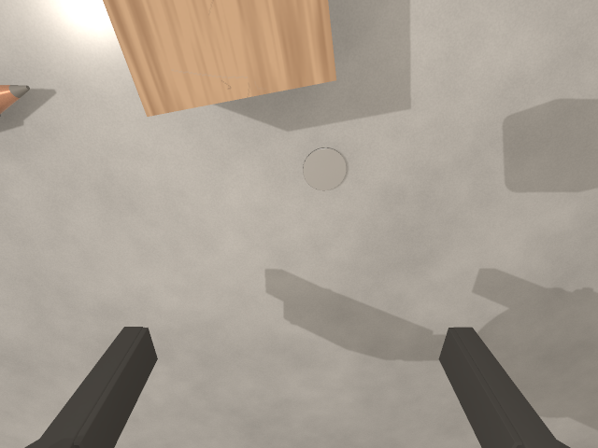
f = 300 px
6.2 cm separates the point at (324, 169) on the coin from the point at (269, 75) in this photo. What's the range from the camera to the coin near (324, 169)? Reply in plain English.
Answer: The distance from the camera to the coin near (324, 169) is 12.6 cm.
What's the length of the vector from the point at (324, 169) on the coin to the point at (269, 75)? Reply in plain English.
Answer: Between the point at (324, 169) on the coin and the point at (269, 75), the distance is 6.2 cm.
